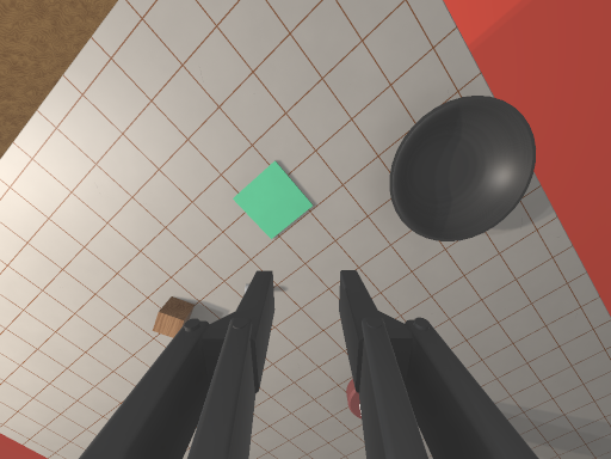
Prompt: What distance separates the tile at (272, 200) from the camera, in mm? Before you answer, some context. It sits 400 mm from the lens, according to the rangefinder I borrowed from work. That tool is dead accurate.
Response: 400 mm.

